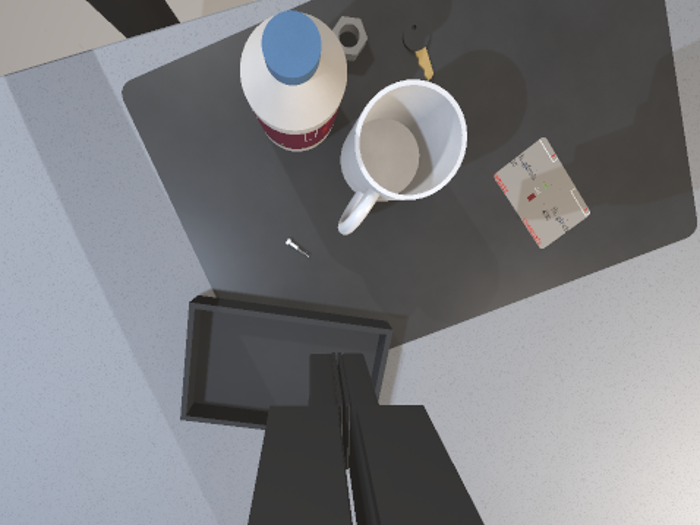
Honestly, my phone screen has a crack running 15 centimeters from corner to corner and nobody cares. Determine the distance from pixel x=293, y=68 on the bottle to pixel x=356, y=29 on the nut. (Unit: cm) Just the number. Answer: 15.4
